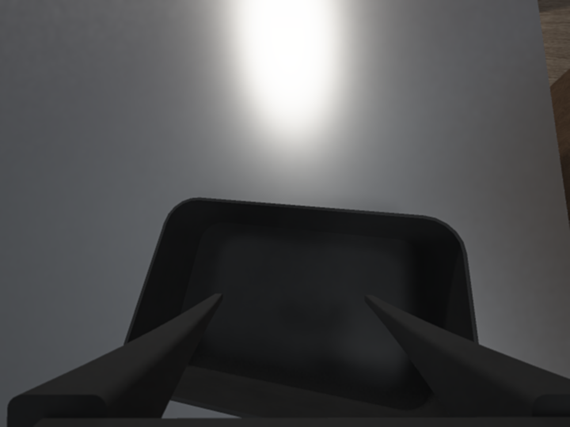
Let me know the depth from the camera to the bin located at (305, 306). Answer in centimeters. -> 27.6 centimeters.
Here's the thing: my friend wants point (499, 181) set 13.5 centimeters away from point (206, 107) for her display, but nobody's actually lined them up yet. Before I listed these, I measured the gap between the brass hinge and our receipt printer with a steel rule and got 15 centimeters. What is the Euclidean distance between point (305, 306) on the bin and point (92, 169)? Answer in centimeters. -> 42.2 centimeters.
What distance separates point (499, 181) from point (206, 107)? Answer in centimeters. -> 46.5 centimeters.
